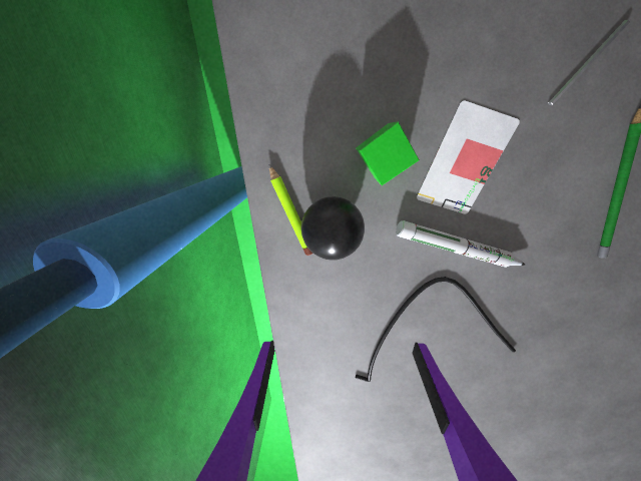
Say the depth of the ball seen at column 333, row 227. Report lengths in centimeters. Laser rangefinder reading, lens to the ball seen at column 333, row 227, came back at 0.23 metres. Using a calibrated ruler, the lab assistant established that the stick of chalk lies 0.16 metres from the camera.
23
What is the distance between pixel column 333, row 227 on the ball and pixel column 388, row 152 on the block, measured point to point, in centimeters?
8.8
